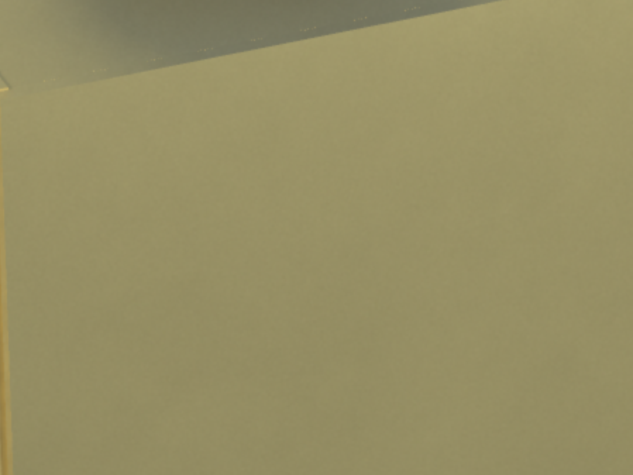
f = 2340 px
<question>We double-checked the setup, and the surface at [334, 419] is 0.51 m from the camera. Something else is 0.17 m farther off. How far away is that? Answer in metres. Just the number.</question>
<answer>0.68</answer>
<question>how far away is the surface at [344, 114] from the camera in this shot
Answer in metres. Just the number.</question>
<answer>0.468</answer>
